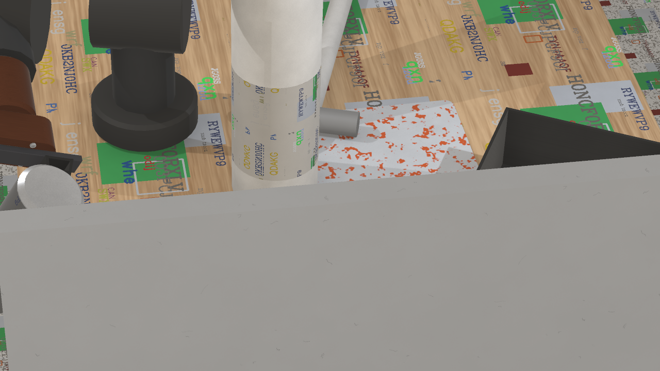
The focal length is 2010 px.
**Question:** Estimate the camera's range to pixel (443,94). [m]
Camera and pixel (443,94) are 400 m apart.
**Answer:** Roughly 2.19 m. The 400 m figure must have the wrong number or unit.

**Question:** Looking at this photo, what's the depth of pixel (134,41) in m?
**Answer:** The camera is 2.02 m from pixel (134,41).

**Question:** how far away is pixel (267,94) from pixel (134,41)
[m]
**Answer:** roughly 0.17 m

